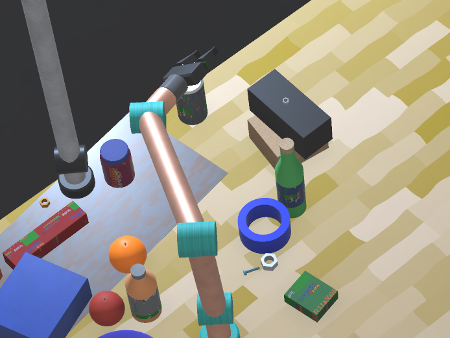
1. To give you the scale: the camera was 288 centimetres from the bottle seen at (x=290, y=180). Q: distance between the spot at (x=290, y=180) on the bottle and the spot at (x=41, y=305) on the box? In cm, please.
41
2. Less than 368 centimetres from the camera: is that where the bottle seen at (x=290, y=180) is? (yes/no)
Yes.
